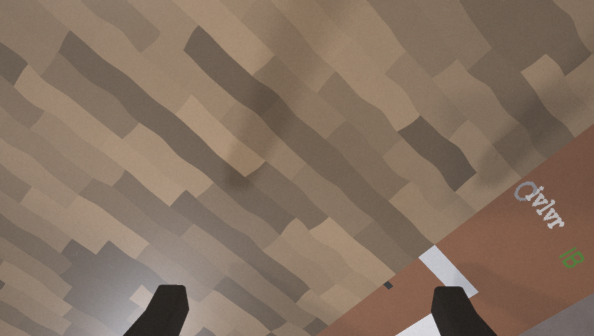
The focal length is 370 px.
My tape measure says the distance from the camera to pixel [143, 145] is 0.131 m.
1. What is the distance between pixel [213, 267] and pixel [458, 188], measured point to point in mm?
Straight line: 100 mm.
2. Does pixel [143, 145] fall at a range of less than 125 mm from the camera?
No.
